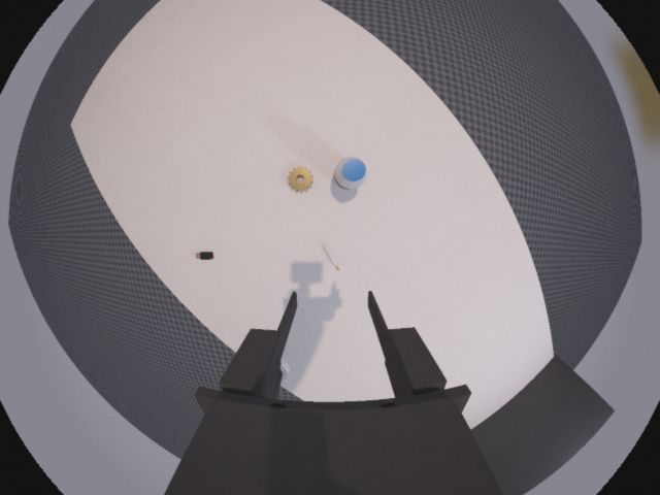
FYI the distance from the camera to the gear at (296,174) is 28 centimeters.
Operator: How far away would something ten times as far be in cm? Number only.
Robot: 280
